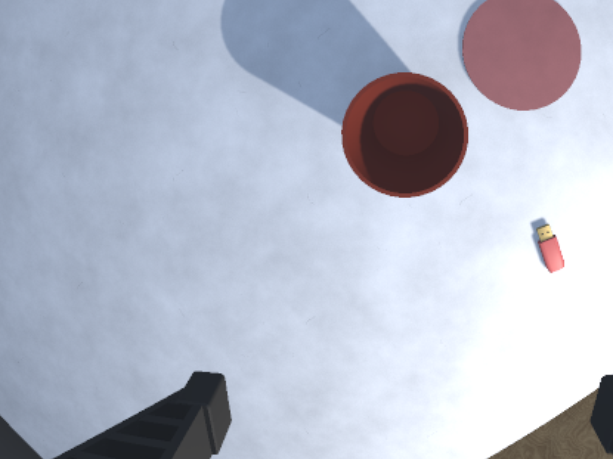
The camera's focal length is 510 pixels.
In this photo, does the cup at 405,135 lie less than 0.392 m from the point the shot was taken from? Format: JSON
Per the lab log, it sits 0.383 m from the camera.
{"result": true}

